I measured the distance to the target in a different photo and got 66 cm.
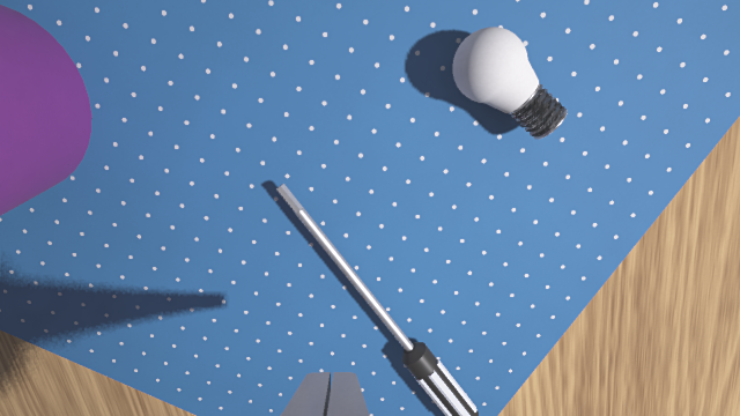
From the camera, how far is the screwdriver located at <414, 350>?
14.7 cm
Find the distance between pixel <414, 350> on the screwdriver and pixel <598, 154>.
8.9 cm
